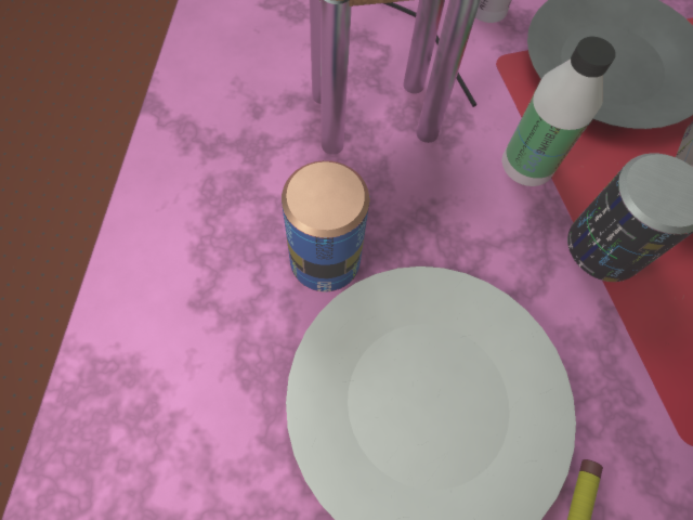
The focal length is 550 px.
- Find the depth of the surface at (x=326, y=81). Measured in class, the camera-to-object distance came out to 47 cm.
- 47 cm
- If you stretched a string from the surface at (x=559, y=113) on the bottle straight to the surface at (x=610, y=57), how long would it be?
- 5.5 cm
